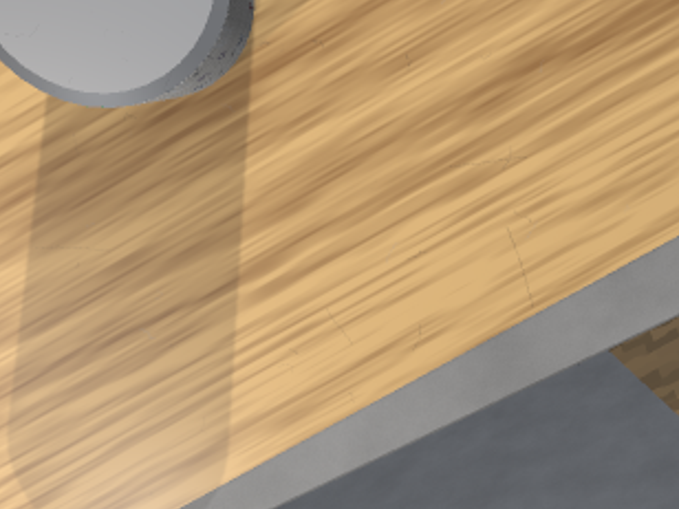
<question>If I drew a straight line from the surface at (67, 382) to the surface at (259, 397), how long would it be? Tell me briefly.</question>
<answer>My estimate is 83 millimetres.</answer>
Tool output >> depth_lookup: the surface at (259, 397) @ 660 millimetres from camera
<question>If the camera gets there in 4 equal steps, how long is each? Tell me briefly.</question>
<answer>It works out to 165 millimetres.</answer>
